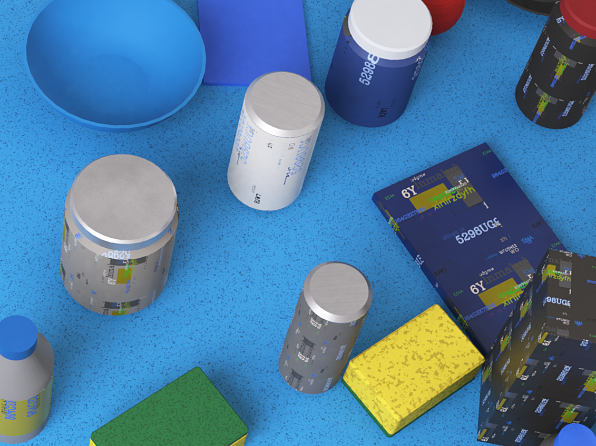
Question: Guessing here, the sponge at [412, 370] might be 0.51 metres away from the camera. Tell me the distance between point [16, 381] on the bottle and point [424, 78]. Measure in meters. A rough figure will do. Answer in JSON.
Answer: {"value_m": 0.53}

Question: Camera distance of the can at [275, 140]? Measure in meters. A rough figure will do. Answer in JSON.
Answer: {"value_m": 1.32}

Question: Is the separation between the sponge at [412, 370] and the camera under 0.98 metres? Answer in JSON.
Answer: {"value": false}

